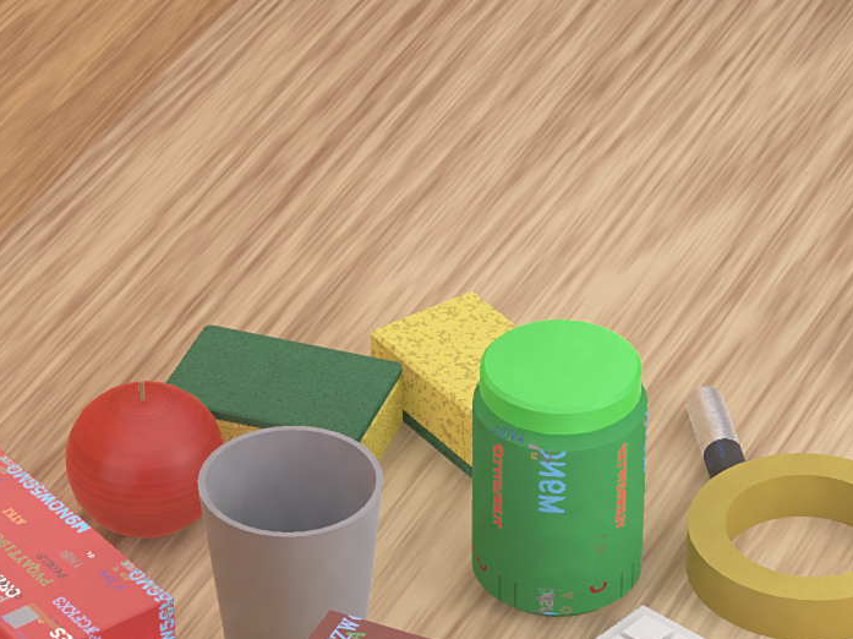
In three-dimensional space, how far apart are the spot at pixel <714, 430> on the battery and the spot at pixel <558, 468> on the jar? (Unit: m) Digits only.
0.16
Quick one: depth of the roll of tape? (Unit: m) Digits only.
1.84
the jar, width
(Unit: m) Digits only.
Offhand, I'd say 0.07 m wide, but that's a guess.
0.08
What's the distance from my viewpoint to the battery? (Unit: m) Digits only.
1.95
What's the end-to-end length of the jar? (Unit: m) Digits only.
0.13
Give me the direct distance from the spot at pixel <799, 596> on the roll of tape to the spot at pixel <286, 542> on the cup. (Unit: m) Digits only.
0.25
